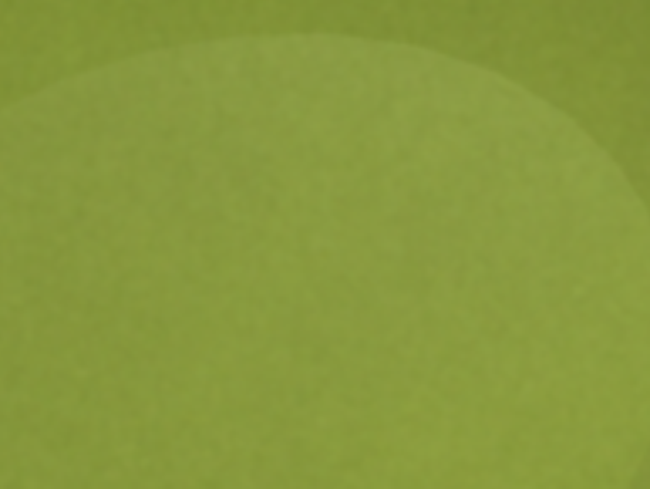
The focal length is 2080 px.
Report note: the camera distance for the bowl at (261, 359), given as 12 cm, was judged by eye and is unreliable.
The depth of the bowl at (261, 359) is 15 cm.
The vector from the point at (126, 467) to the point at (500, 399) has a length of 3 cm.
